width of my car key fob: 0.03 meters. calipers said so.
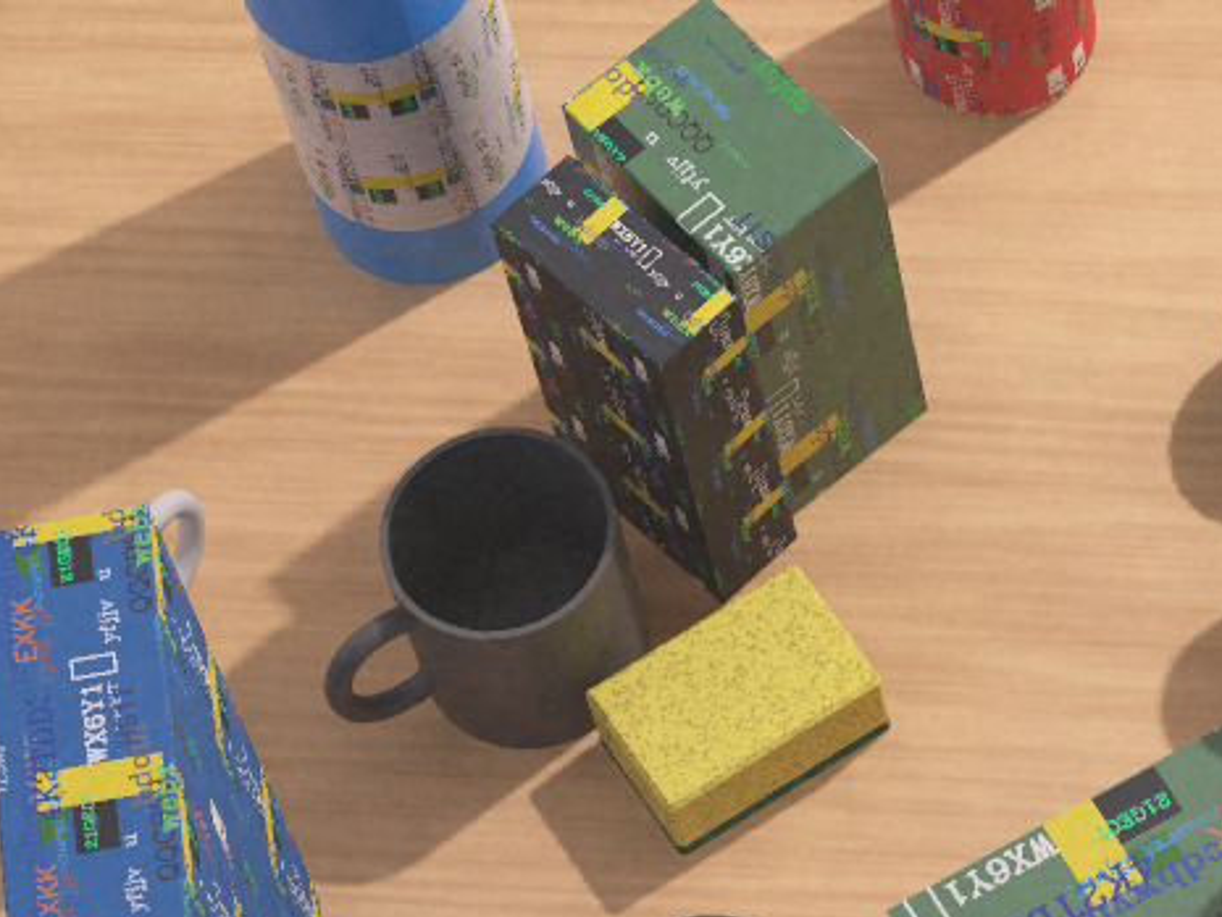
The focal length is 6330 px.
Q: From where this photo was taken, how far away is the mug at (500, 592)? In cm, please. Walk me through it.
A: Actual span ~ 10.4 cm
Endpoints: (382, 553), (647, 648)
Span in pixels = sqrt((647 - 382)**2 + (648 - 553)**2) = 282 px
Distance from the camera = focal length * actual span / span in pixels = 6330 * 10.4 / 282 = 233.4 cm
